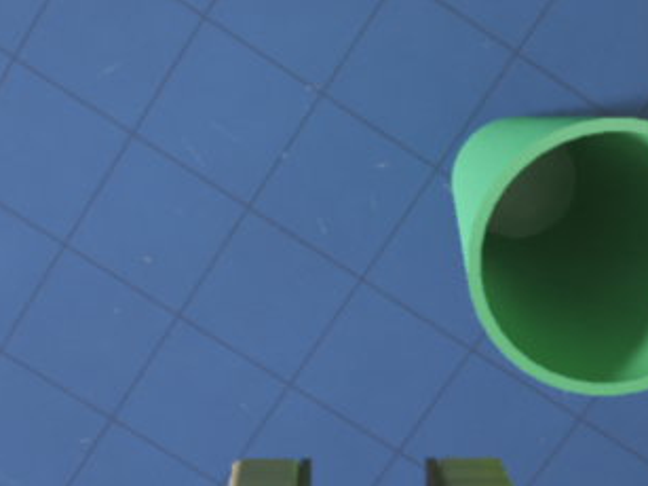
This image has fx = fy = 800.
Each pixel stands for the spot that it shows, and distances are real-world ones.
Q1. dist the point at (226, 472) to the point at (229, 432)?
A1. Around 1.7 cm, point to point.

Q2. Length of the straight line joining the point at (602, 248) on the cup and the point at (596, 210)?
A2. ~1.9 cm

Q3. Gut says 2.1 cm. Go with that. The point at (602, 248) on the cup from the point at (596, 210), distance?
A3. Roughly 1.9 cm in a straight line.

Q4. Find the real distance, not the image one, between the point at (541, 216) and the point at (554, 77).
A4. Close to 5.1 cm.

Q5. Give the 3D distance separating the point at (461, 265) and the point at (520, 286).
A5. approx 5.6 cm

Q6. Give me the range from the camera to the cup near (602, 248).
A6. The cup near (602, 248) sits about 25.9 cm away.

